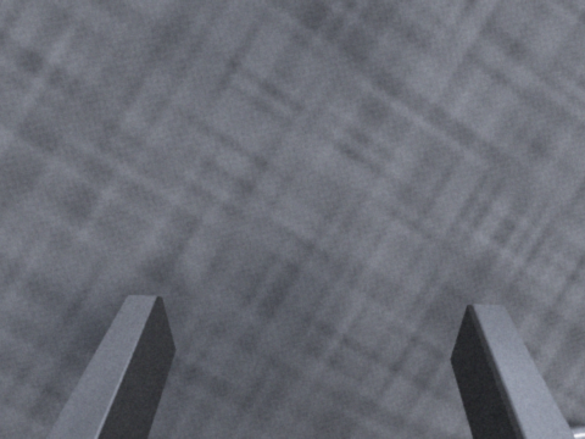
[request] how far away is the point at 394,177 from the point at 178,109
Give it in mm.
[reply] About 57 mm apart.
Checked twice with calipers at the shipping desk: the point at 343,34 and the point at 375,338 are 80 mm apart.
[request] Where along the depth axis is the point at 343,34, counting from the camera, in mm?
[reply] It's 110 mm away.
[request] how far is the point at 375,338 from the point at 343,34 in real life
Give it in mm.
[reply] It comes to 80 mm.
